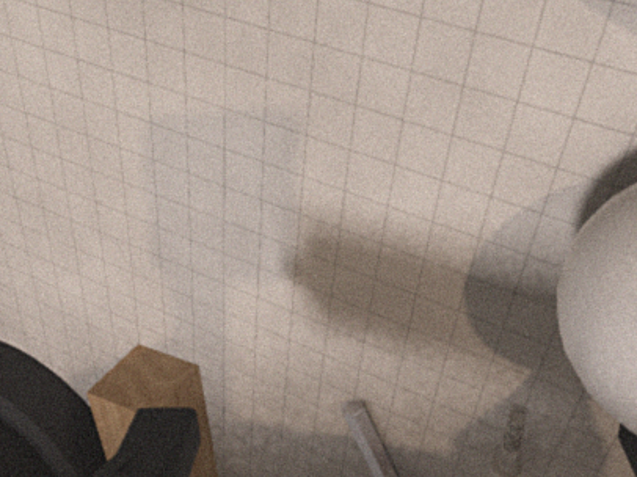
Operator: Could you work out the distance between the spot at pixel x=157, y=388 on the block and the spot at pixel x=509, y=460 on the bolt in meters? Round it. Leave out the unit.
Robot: 0.1
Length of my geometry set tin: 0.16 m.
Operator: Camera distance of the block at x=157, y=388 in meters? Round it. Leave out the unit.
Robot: 0.19
